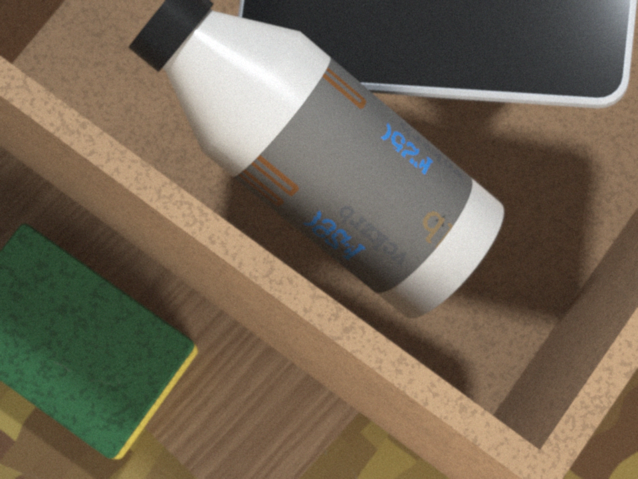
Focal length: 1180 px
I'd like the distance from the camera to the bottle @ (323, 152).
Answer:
The scene depth at the bottle @ (323, 152) is 0.385 m.
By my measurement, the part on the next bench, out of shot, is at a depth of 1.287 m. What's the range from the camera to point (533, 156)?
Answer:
Seen from the camera, point (533, 156) lies at a depth of 0.557 m.
